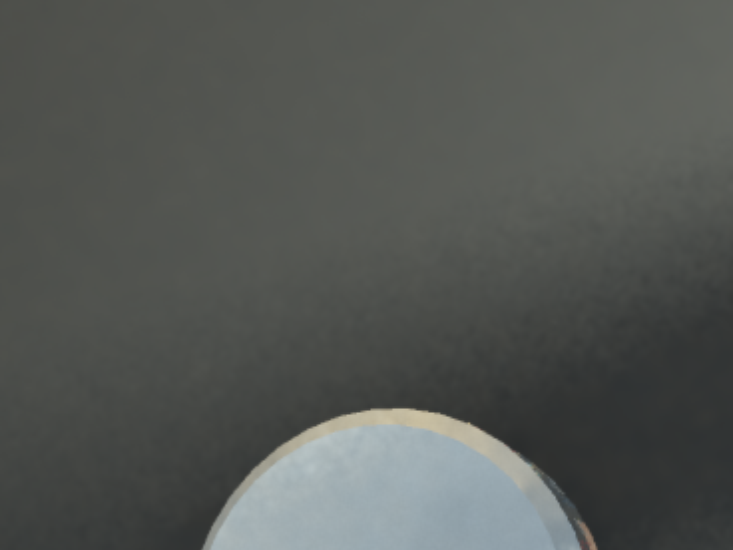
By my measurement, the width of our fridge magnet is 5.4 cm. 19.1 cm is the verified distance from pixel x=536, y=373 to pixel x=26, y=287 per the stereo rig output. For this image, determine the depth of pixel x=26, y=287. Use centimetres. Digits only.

34.9

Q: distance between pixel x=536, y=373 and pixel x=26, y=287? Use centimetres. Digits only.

19.1

